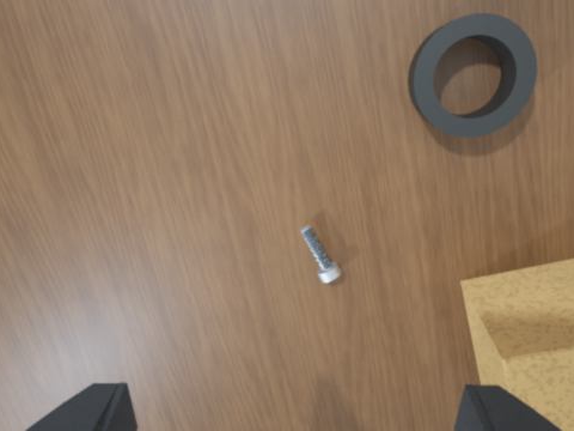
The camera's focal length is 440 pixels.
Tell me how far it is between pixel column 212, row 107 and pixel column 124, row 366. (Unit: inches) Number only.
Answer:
6.5
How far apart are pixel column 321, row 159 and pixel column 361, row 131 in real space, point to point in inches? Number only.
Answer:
0.9
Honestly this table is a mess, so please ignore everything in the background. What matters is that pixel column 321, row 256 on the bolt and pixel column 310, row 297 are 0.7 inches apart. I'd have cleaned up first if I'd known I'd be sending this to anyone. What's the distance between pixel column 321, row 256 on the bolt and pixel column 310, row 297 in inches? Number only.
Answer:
0.7
